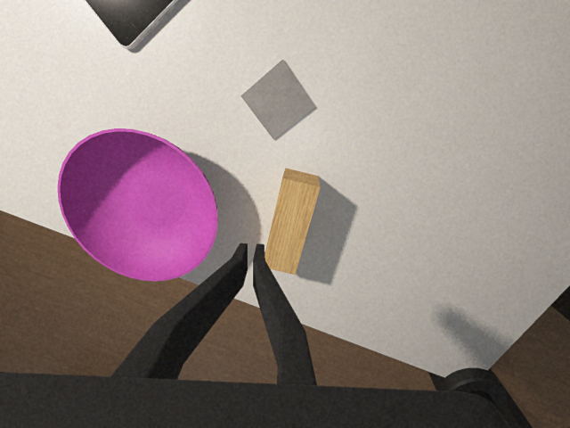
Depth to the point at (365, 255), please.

0.37 metres

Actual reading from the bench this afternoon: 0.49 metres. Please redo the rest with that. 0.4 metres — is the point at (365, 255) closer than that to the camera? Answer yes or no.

No

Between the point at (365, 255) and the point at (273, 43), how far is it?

0.35 metres

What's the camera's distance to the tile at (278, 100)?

0.41 metres

